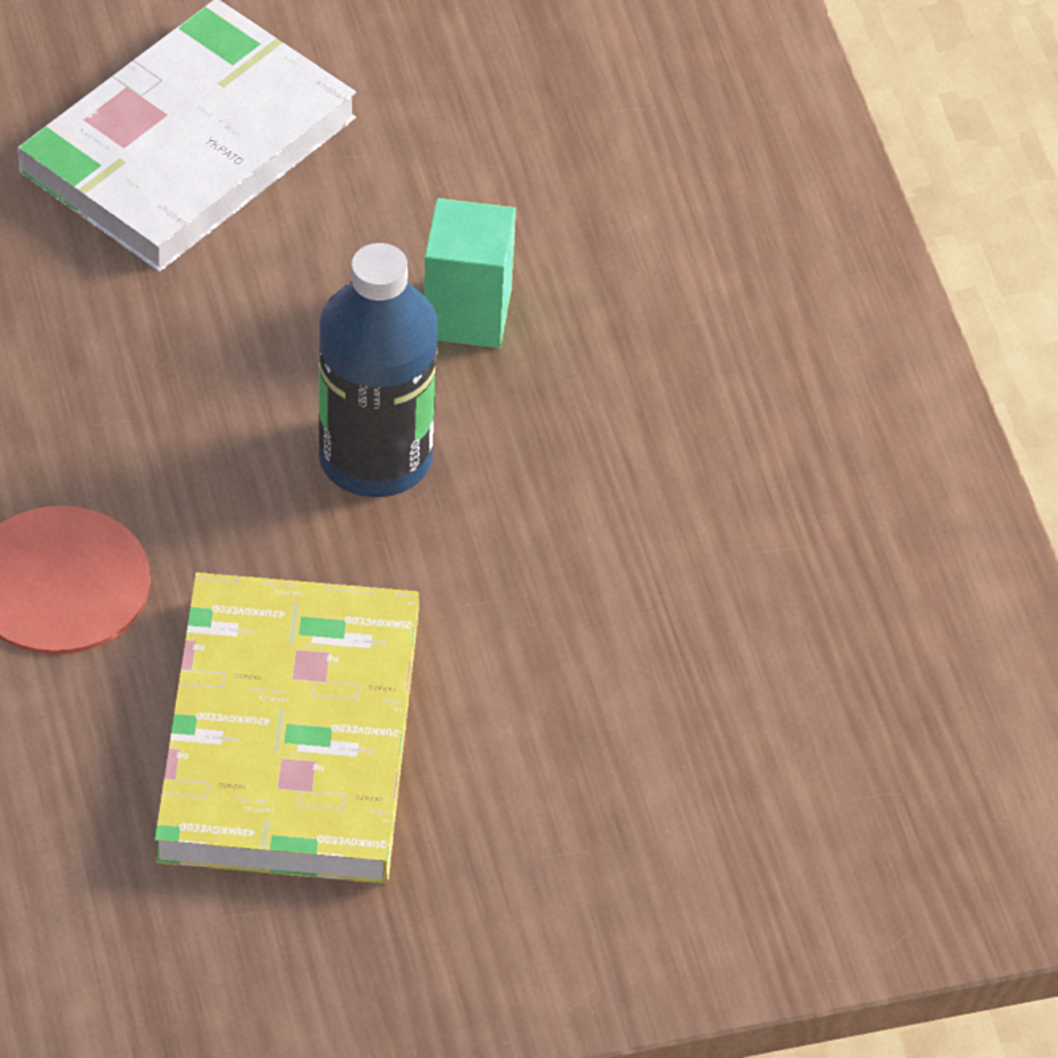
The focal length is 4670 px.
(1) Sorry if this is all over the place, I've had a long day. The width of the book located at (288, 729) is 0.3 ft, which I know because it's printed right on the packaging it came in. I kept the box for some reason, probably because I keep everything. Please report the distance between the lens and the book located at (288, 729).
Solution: The book located at (288, 729) sits 6.1 ft from the camera.
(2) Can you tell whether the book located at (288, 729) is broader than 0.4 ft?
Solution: No.
